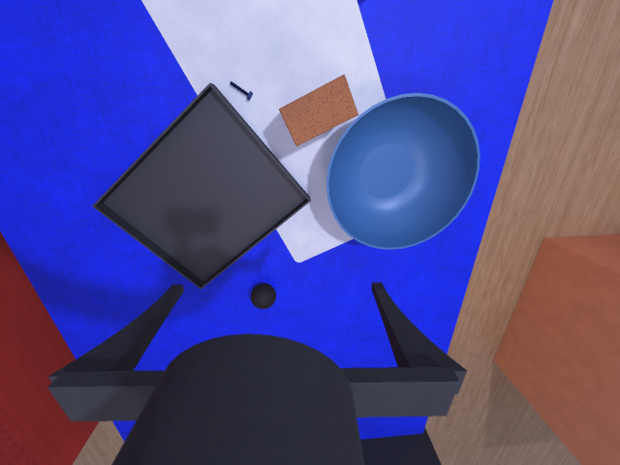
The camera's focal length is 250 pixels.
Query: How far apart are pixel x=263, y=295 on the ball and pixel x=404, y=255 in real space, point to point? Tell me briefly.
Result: Around 23 centimeters, point to point.
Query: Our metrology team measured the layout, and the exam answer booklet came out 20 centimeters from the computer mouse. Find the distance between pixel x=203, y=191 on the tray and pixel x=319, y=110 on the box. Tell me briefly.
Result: Close to 19 centimeters.
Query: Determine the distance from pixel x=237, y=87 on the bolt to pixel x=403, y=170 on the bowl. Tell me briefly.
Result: Estimated: 23 centimeters.
